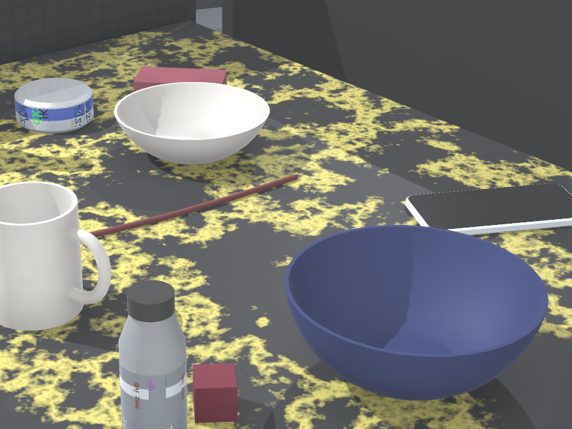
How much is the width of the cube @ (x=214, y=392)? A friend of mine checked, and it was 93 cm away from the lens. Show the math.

Depth = 93.0 cm (from the question)
Opposite edges: (193, 393), (238, 392)
Apparent size = sqrt((238 - 193)^2 + (393 - 392)^2) = 45 px
Focal length ≈ 1170 px
Physical size = depth * apparent size / focal length = 93.0 * 45 / 1170 = 3.6 cm
